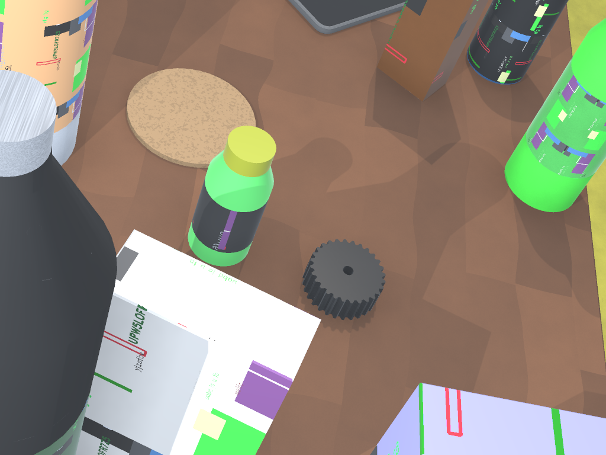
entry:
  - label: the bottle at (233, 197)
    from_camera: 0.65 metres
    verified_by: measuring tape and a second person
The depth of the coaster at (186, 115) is 0.773 metres.
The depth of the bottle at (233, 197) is 0.65 metres.
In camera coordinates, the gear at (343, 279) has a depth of 0.697 metres.
